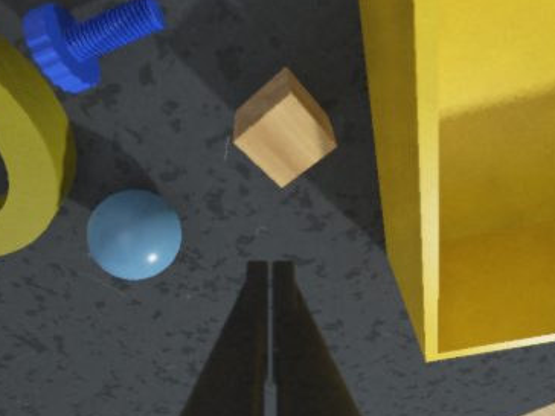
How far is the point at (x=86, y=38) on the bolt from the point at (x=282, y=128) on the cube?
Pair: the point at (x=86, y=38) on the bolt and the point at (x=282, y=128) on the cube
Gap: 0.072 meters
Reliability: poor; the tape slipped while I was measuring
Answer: Roughly 0.075 meters.
